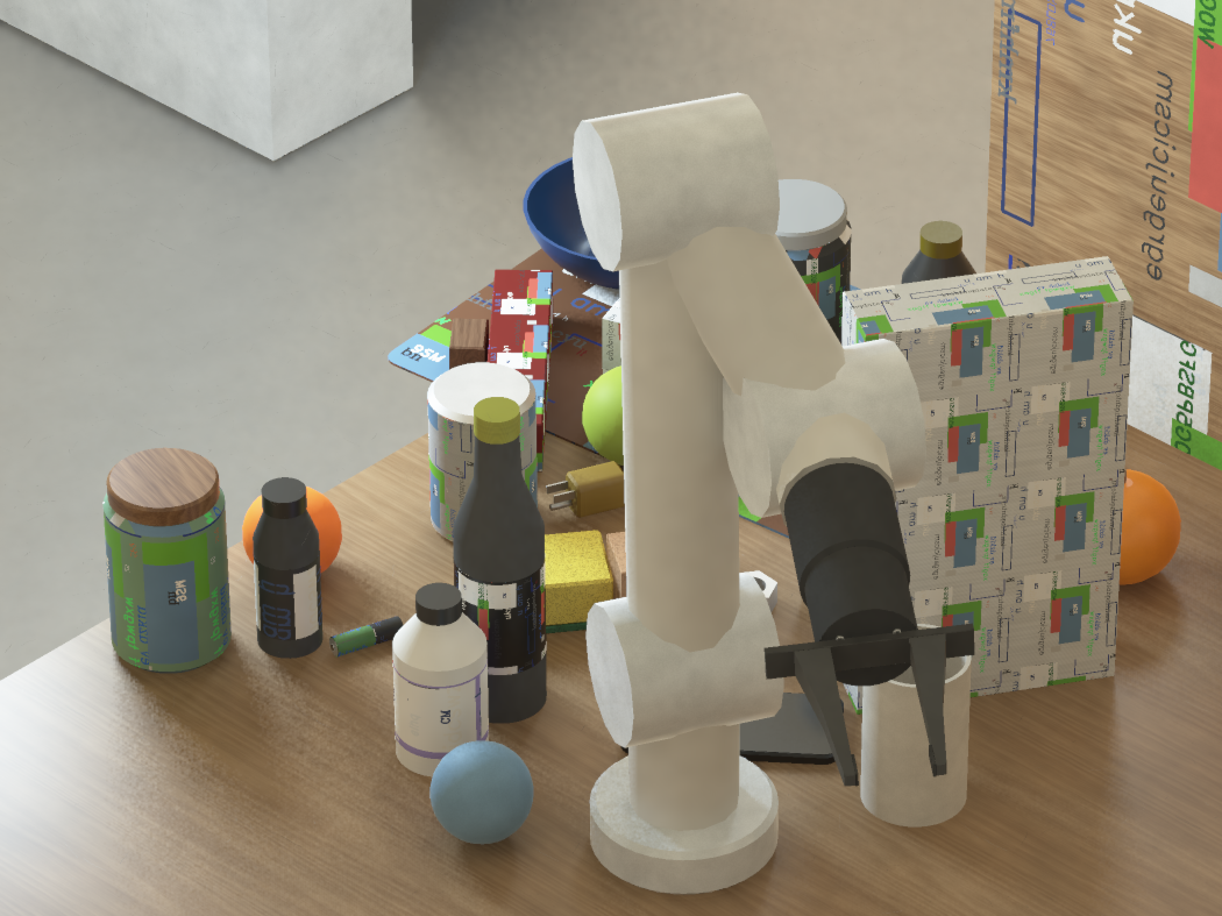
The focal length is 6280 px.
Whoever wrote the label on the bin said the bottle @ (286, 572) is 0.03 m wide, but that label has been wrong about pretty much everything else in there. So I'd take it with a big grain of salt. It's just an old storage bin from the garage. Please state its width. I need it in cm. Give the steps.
Distance ≈ 418.4 cm
Endpoints: (254, 569), (319, 566)
Size in pixels = sqrt((319 - 254)^2 + (569 - 566)^2) = 65 px
Physical size = distance * size in pixels / focal length = 418.4 * 65 / 6280 = 4.3 cm
